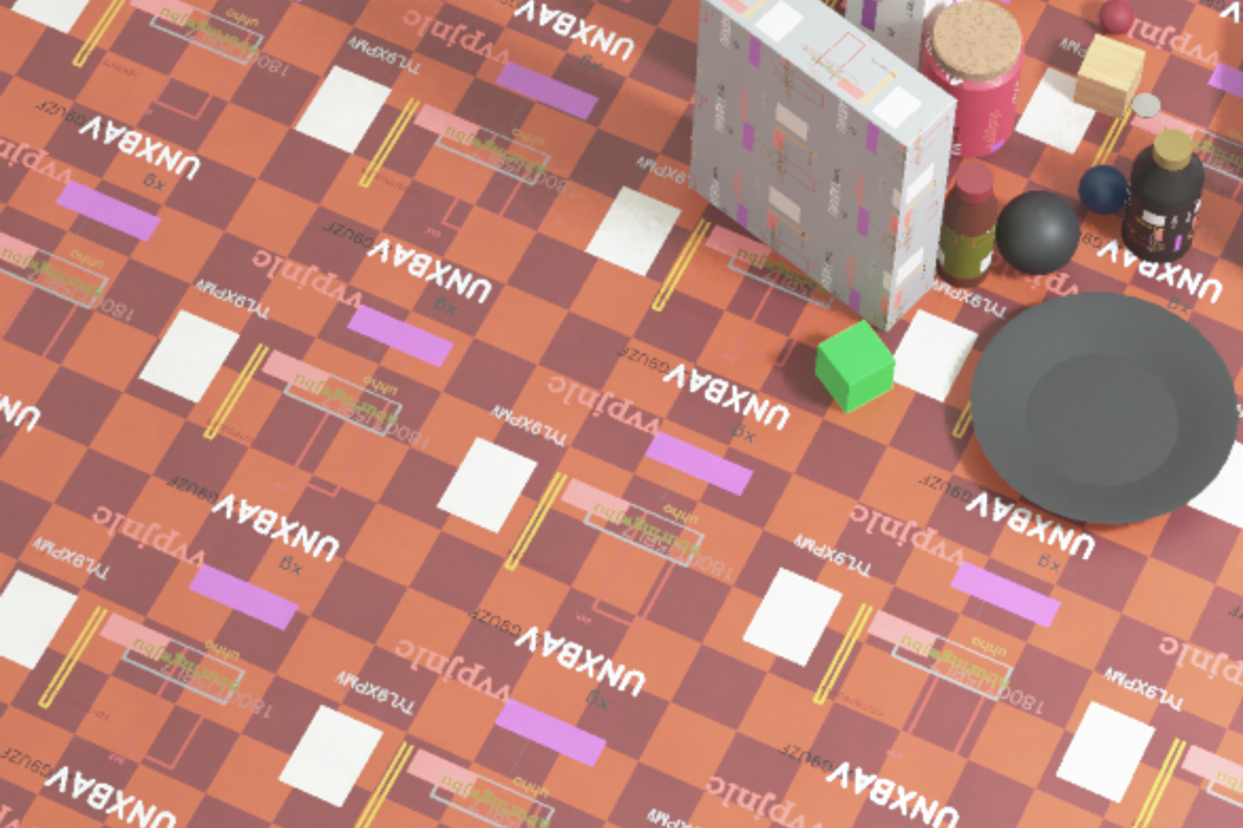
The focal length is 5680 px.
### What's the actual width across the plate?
0.21m

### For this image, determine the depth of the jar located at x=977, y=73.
4.43m

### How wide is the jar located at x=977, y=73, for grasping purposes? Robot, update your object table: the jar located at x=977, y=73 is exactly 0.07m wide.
0.07m

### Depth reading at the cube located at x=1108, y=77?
4.44m

